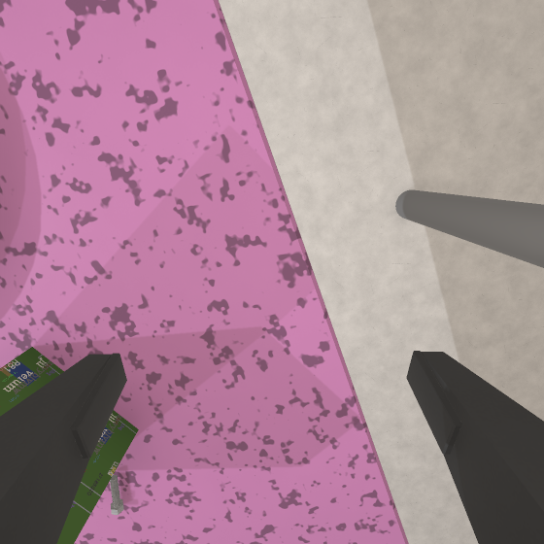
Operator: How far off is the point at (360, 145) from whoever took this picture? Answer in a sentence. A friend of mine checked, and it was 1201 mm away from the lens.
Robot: The point at (360, 145) is at a depth of 1201 mm.
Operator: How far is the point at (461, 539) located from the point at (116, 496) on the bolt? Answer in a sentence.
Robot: Going straight from the point at (116, 496) on the bolt to the point at (461, 539) covers 2080 mm.
